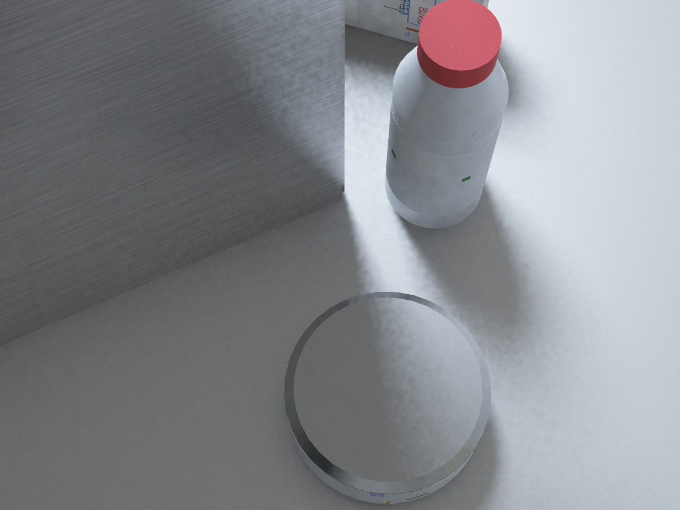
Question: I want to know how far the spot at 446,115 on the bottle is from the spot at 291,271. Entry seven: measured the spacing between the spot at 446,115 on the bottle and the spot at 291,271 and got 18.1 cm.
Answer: 18.1 cm

